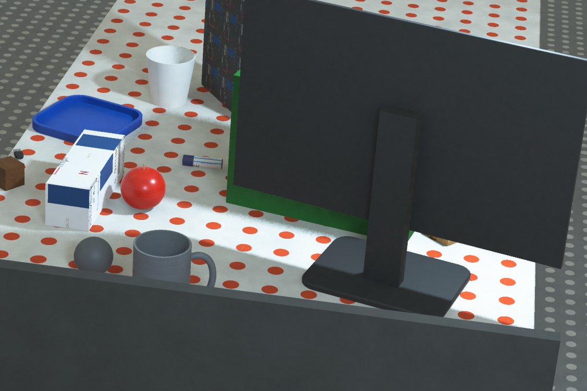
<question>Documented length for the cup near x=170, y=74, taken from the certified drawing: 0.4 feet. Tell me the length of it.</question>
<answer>0.4 feet.</answer>
